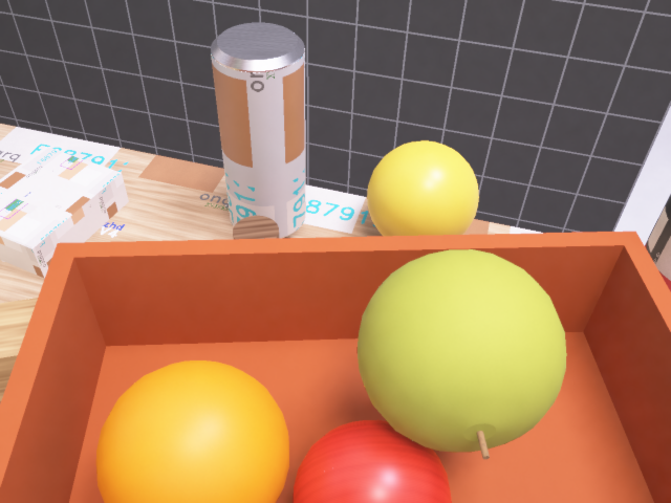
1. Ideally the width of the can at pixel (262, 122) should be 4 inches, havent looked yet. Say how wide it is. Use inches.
2 inches
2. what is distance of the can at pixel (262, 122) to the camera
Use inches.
14.6 inches
